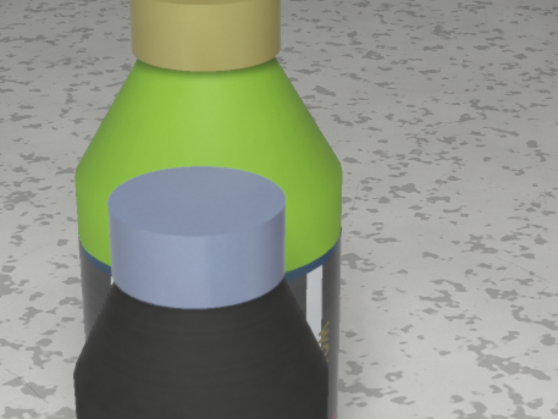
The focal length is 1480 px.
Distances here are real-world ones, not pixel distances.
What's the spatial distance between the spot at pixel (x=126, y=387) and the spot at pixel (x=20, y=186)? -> 29.7 cm
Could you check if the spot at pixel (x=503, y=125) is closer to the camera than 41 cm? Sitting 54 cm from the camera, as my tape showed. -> Nope
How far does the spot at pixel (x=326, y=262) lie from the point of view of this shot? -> 27.8 cm
